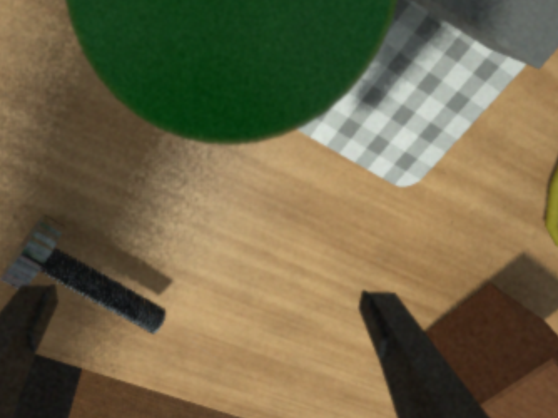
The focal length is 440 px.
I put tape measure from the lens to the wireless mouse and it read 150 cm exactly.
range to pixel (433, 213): 20 cm
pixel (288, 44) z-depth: 7 cm
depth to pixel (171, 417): 164 cm
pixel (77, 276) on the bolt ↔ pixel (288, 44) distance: 14 cm
